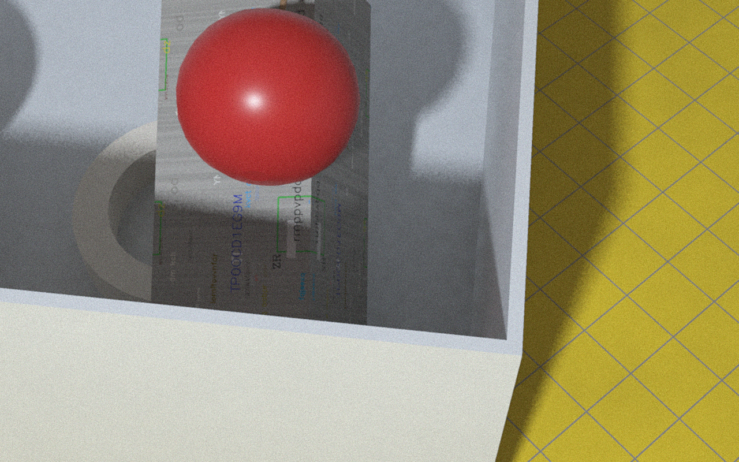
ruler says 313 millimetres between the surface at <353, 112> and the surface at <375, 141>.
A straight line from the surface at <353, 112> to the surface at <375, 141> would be 313 millimetres long.
